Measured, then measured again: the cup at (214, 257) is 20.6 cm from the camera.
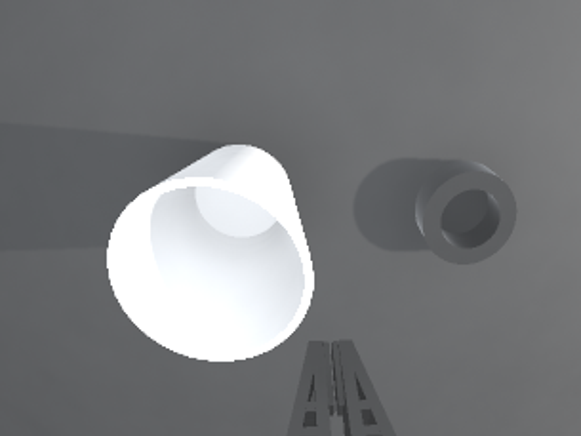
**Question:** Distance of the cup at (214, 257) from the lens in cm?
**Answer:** 20.6 cm

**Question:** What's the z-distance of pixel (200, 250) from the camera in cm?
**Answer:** 20.5 cm

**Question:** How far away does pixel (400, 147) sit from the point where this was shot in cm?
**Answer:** 20.8 cm

